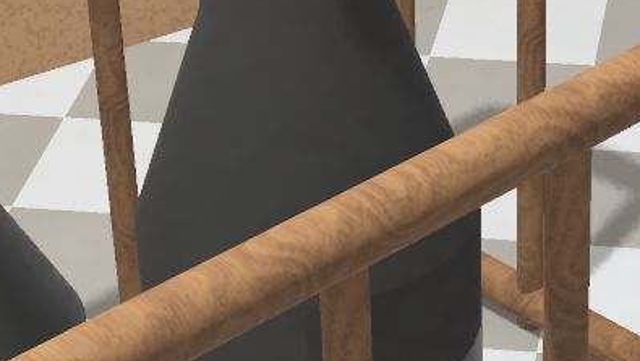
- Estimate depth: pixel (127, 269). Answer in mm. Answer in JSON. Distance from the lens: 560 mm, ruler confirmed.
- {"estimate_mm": 560}
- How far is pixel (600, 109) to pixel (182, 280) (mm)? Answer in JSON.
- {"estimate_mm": 76}
